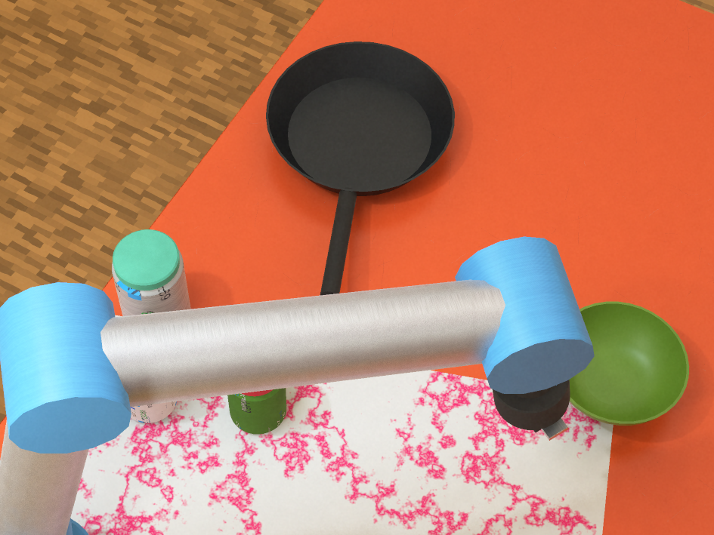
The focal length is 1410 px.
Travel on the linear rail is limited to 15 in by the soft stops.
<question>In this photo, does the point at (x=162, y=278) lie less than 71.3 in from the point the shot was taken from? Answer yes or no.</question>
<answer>yes</answer>
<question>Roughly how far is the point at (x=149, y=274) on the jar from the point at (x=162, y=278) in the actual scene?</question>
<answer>Around 0.6 in, point to point.</answer>
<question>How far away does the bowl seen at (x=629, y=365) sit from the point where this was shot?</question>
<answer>Estimated at 65 in.</answer>
